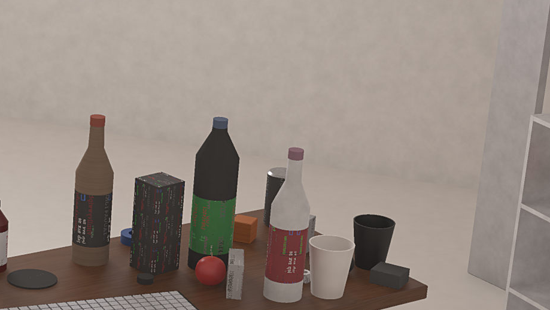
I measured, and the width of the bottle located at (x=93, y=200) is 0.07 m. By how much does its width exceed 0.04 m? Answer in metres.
0.03

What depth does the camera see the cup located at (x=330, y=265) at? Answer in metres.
3.33

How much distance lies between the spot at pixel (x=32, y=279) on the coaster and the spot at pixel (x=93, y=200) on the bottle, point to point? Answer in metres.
0.19

